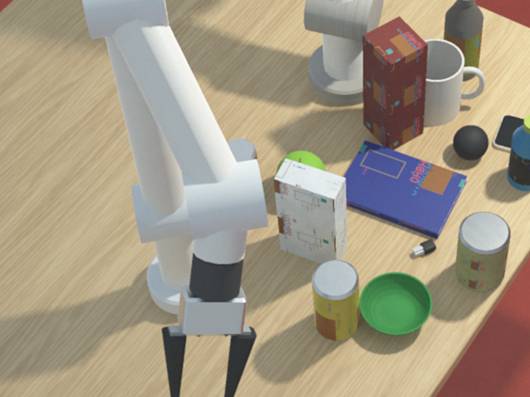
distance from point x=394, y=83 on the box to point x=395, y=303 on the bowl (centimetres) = 33
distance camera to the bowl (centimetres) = 190
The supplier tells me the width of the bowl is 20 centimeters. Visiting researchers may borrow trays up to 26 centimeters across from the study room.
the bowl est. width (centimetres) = 20
